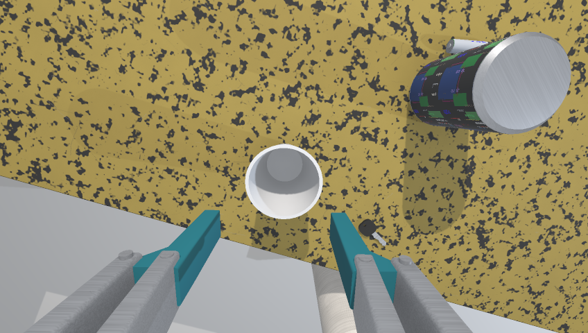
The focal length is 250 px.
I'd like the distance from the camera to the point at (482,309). That's 36.5 centimetres.
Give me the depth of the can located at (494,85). I'd estimate 18.7 centimetres.
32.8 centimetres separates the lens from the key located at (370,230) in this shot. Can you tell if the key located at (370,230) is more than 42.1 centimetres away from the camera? no
